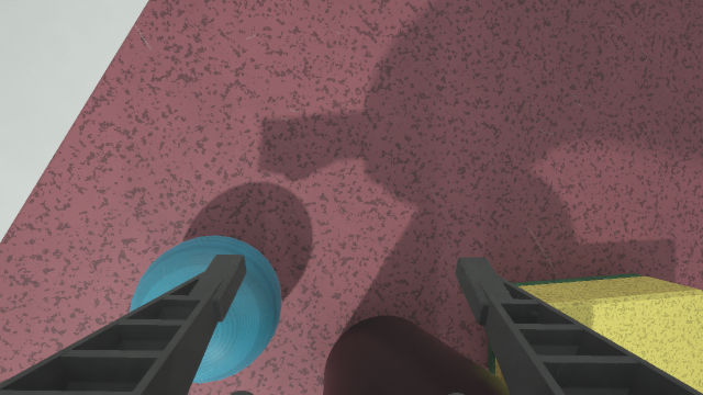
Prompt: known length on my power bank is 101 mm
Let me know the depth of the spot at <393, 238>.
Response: 189 mm.

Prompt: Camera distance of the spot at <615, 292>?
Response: 180 mm.

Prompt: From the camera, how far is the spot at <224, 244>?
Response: 138 mm.

